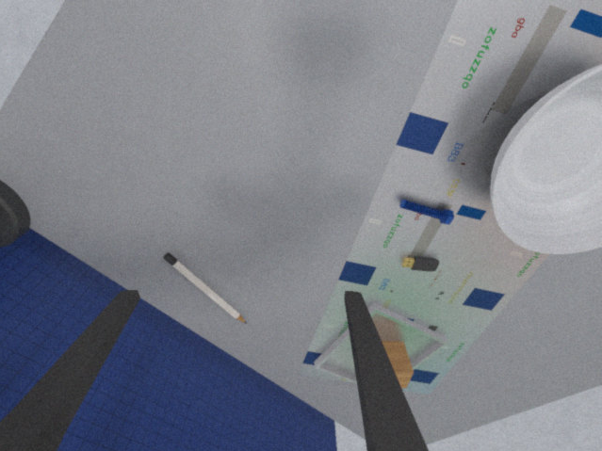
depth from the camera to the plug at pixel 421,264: 37.7 centimeters
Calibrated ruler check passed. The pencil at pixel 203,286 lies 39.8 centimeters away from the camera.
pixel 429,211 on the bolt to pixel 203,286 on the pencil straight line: 28.8 centimeters
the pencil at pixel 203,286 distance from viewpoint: 39.8 centimeters
